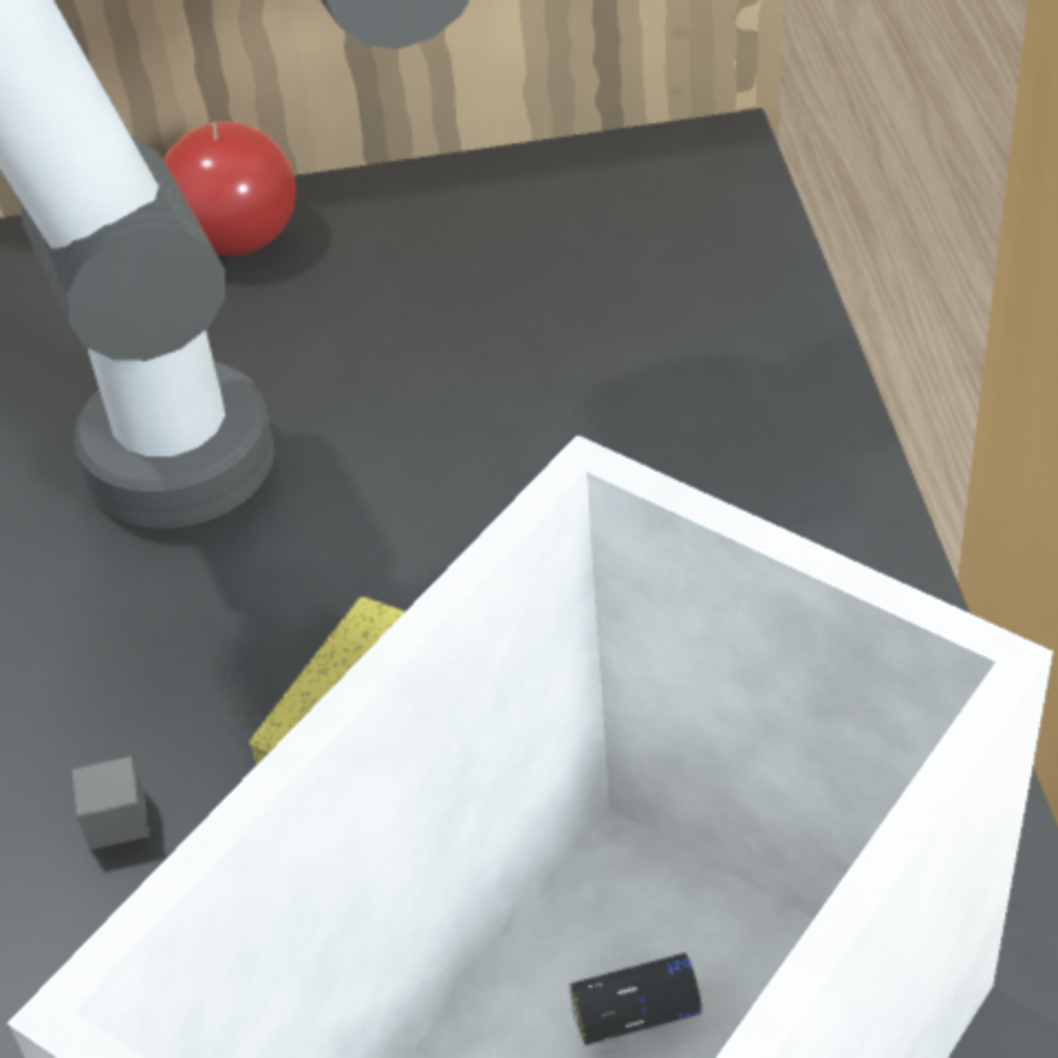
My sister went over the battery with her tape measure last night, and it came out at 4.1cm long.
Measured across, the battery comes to 2cm.
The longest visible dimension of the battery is 4.1cm.
